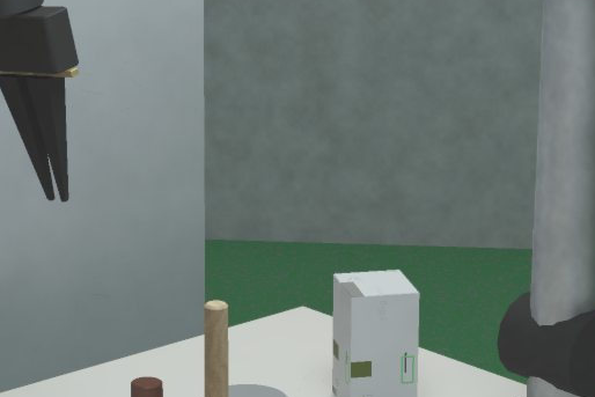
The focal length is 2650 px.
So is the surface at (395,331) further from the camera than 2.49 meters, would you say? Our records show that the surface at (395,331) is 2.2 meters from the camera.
nope

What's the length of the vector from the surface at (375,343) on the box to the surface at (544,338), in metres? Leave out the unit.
0.17

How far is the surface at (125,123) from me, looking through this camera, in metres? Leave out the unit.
2.5

